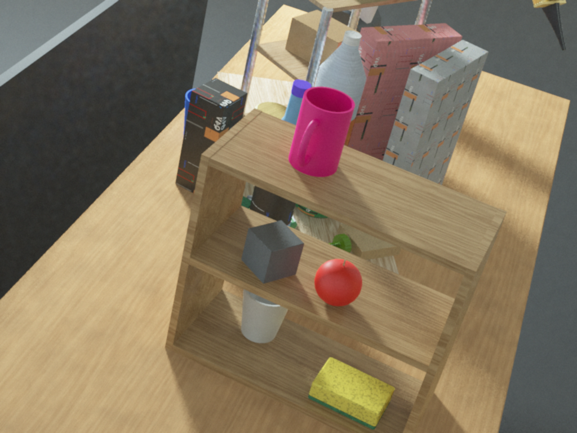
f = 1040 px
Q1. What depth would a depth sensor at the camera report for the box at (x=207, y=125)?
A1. 1.8 m

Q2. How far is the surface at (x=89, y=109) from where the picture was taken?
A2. 2.2 m

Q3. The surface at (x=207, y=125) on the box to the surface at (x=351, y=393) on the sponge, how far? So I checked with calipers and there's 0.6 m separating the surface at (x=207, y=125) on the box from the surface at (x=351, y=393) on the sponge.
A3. 0.6 m

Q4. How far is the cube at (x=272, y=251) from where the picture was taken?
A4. 1.5 m

